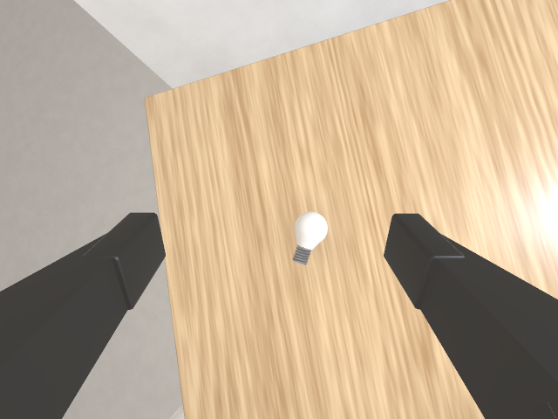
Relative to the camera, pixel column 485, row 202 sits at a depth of 21.8 cm.
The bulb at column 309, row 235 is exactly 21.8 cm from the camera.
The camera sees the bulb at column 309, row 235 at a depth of 21.8 cm.
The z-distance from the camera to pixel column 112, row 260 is 7.3 cm.
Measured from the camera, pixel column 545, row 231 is 20.8 cm away.
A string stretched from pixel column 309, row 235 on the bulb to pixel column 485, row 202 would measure 14.5 cm.
